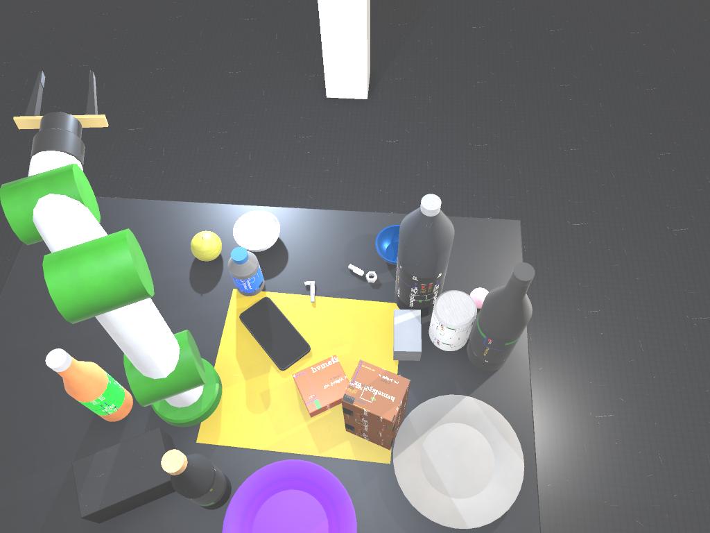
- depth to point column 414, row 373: 1070 mm
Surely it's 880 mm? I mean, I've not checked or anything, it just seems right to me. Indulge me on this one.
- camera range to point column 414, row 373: 1070 mm
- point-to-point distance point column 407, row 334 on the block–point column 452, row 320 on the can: 97 mm
